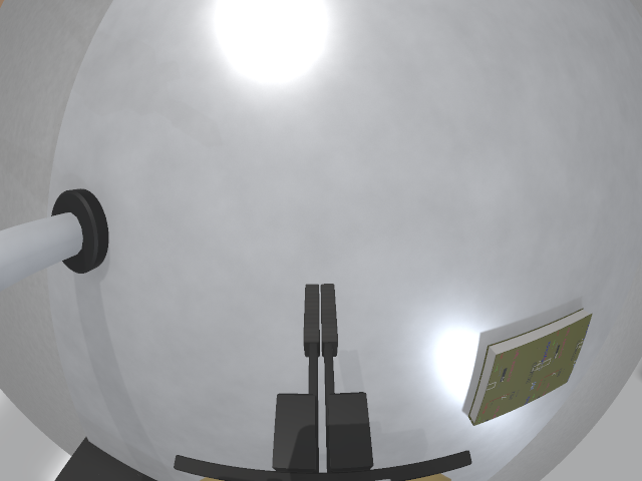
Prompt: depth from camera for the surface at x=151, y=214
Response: 20.9 cm.

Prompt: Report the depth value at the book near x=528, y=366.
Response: About 23.4 cm from the camera.

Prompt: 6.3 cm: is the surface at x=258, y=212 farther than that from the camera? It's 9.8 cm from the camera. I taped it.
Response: yes

